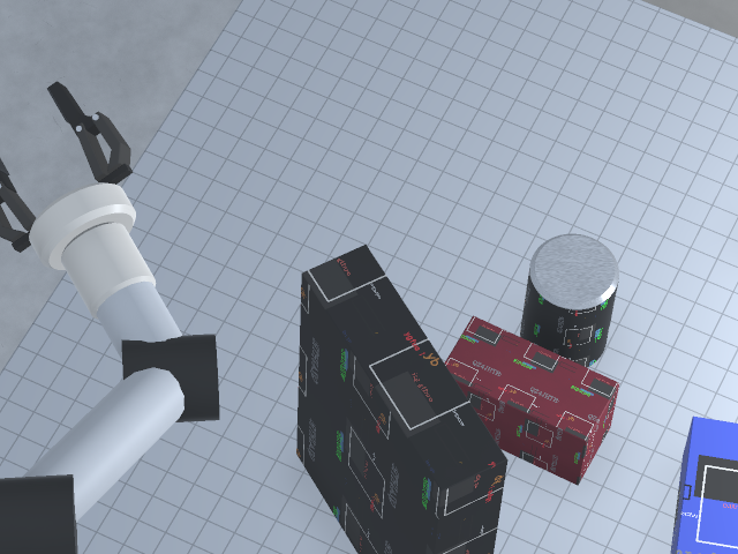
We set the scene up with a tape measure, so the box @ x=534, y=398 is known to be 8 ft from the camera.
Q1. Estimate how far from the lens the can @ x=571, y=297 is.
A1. 8 ft

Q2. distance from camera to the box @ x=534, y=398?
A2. 8 ft

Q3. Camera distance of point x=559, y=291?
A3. 8 ft

